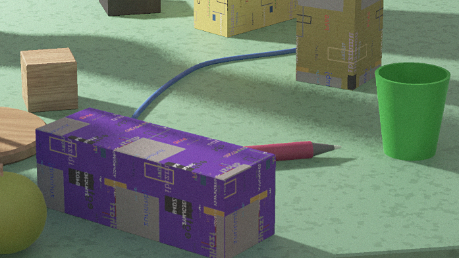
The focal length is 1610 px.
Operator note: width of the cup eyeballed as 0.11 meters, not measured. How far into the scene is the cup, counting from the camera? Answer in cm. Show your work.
Real size ≈ 5.9 cm
Endpoints: (379, 111), (443, 111)
Apparent size = 443 − 379 = 64 px
Distance = focal length × real size / apparent size = 1610 × 5.9 / 64 = 148.4 cm
